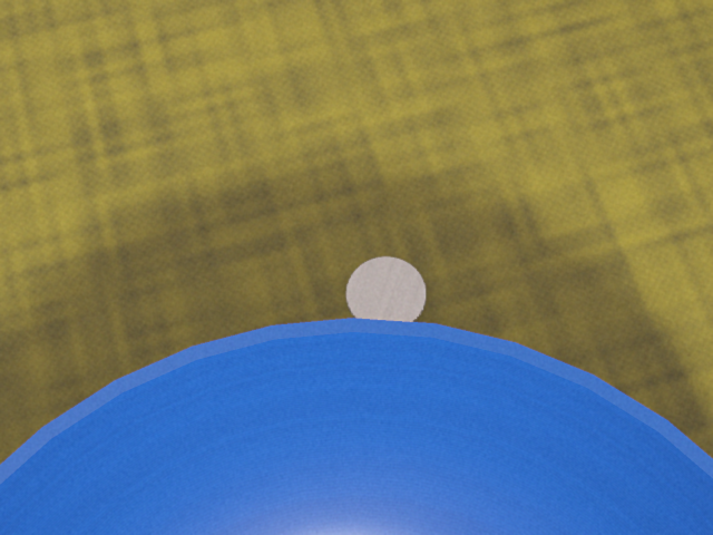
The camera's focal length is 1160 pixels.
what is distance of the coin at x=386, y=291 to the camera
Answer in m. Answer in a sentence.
The camera sees the coin at x=386, y=291 at a depth of 0.299 metres.
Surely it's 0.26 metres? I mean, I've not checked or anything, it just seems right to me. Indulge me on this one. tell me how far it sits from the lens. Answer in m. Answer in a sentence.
The z-distance from the camera to the coin at x=386, y=291 is 0.299 metres.
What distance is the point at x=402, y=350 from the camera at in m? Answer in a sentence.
The point at x=402, y=350 is at a depth of 0.234 metres.
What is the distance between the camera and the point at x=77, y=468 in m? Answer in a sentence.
The point at x=77, y=468 is at a depth of 0.233 metres.
